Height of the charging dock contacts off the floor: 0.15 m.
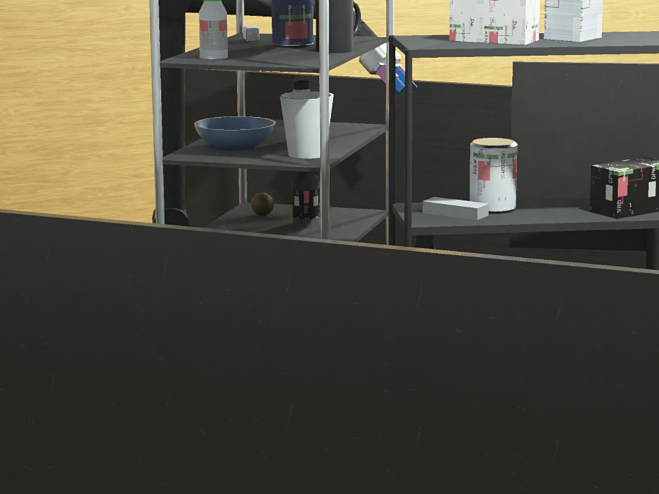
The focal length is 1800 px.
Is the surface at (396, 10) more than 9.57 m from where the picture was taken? nope
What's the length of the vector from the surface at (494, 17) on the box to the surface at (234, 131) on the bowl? roughly 0.55 m
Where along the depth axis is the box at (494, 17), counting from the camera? roughly 2.76 m
